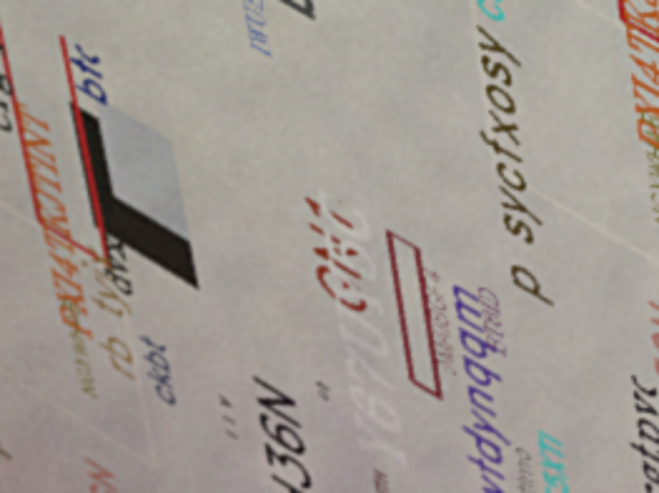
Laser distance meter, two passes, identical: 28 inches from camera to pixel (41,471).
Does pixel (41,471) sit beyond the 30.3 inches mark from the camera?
nope
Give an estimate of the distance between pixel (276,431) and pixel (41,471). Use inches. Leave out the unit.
1.9
